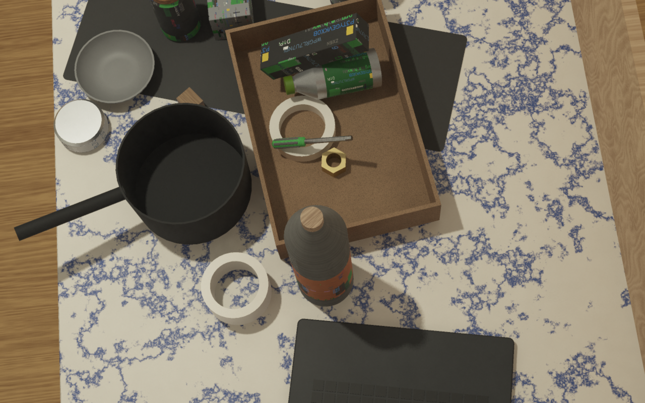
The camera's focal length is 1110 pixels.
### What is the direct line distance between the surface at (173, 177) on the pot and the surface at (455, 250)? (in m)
roughly 0.47 m

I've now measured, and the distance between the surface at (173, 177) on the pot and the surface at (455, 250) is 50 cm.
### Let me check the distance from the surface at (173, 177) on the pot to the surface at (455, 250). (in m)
0.5 m

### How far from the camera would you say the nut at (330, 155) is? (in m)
roughly 1.9 m

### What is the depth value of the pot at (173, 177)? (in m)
roughly 1.92 m

